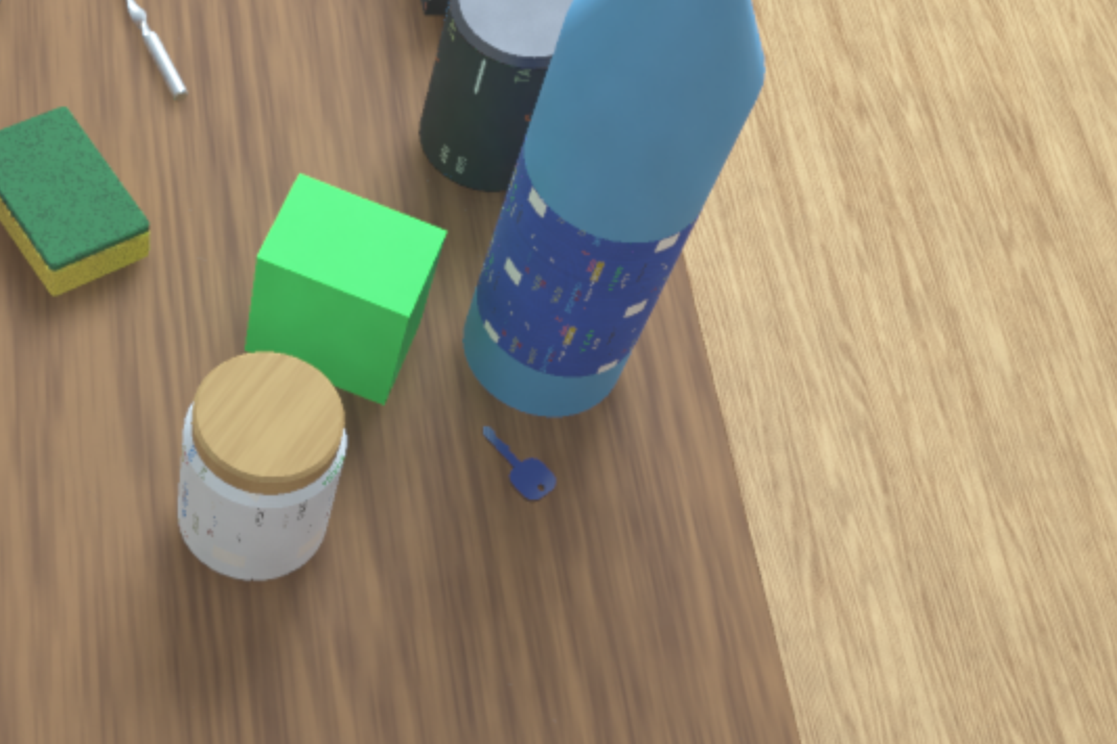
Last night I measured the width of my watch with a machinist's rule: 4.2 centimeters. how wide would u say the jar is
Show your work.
Distance from the camera ≈ 75.5 cm
Edge pixels: (182, 455), (337, 477)
Size in pixels = √((337 − 182)² + (477 − 455)²) = 157 px
Focal length ≈ 1710 px
Real size = distance from the camera × size in pixels / focal length = 75.5 × 157 / 1710 = 6.9 cm
